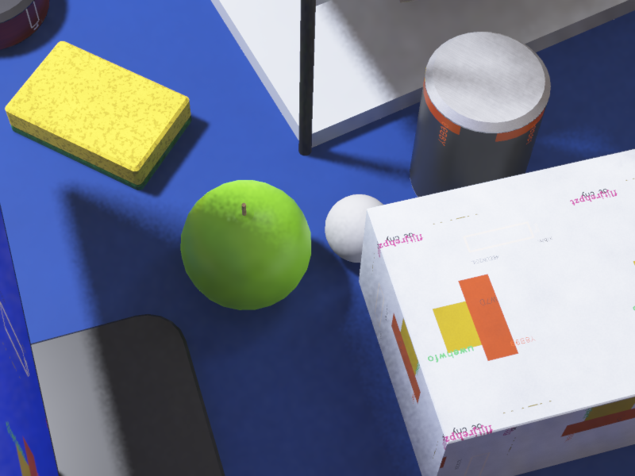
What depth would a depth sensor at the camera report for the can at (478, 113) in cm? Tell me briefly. The camera depth at the can at (478, 113) is 68.4 centimetres.
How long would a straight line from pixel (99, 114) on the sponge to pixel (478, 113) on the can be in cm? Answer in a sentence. Between pixel (99, 114) on the sponge and pixel (478, 113) on the can, the distance is 25.4 centimetres.
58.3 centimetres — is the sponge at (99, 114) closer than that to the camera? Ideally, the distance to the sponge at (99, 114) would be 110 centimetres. no
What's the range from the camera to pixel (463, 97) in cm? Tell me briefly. Along the camera's viewing axis, pixel (463, 97) is 69 centimetres out.
